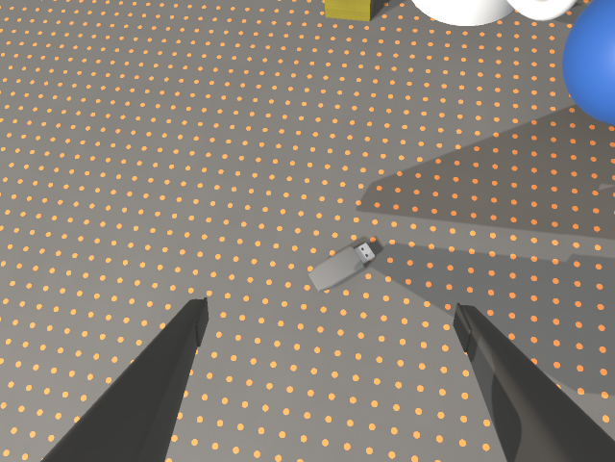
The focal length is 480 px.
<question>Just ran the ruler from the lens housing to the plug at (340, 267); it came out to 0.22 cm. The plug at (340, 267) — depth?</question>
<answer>That 0.22 cm doesn't fit this picture. I'd estimate 0.222 m.</answer>
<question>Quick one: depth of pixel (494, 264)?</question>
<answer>0.222 m</answer>
